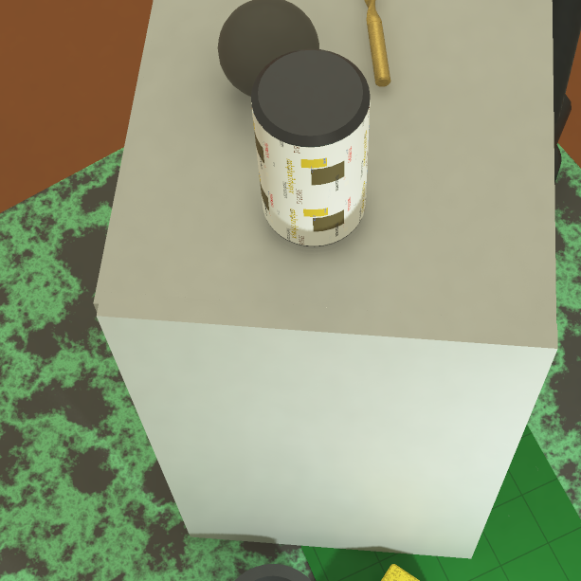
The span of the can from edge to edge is 2.5 inches.
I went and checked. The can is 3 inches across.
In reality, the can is 3 inches wide.
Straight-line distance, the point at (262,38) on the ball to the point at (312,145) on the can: 6.4 inches.
